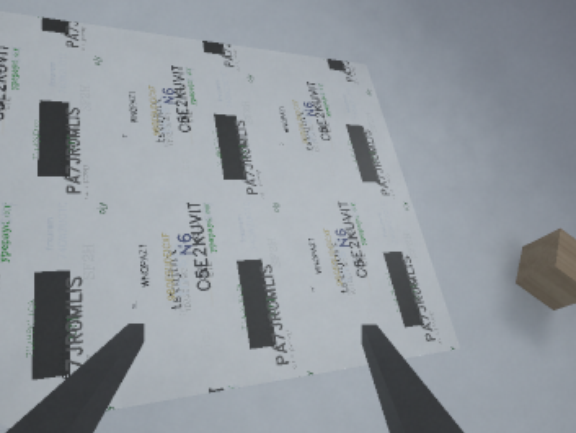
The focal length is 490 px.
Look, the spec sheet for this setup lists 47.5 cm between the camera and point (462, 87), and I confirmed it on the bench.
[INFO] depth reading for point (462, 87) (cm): 47.5
